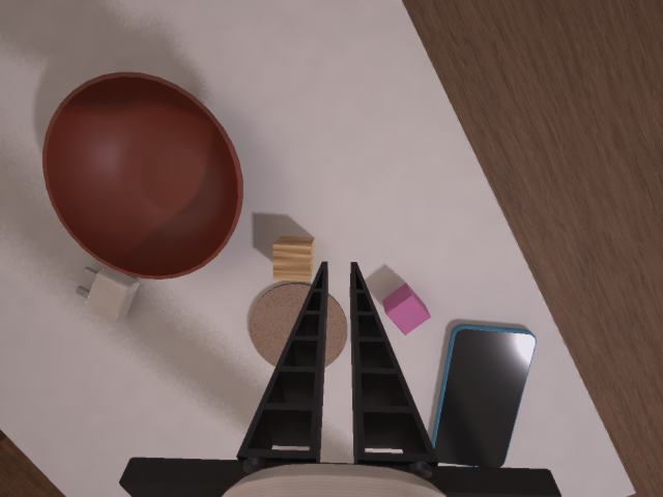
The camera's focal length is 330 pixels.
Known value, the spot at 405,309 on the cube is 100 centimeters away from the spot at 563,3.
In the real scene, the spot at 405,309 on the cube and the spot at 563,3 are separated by 100 centimeters, point to point.
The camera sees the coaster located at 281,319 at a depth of 34 centimeters.
